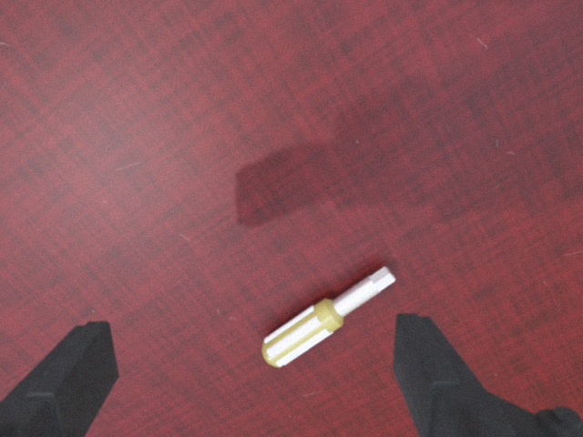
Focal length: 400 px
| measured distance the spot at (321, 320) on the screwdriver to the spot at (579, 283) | 0.145 m |
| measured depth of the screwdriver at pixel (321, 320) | 0.202 m |
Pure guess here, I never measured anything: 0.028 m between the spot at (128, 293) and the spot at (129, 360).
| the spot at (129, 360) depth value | 0.226 m |
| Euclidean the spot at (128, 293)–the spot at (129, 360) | 0.043 m |
